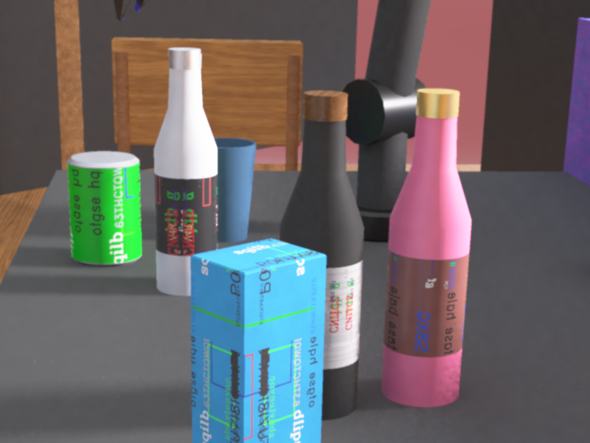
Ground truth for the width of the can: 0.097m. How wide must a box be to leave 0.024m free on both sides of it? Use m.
0.145

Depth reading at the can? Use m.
1.538

